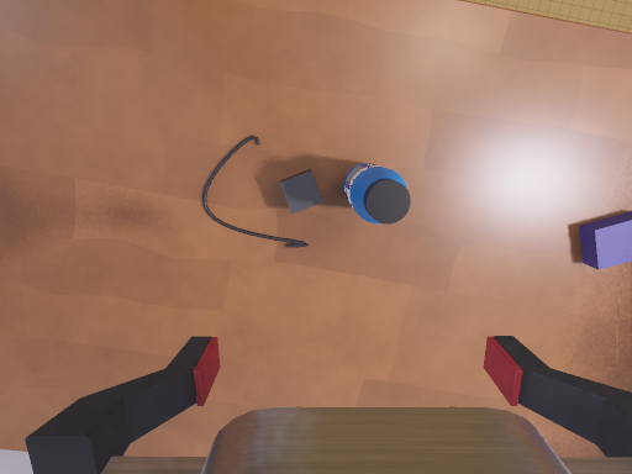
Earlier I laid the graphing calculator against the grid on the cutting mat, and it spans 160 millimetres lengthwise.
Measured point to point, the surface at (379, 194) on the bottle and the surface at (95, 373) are 351 millimetres apart.
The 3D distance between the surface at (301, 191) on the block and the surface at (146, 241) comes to 161 millimetres.
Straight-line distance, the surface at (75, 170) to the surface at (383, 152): 281 millimetres.
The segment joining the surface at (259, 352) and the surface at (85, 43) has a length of 322 millimetres.
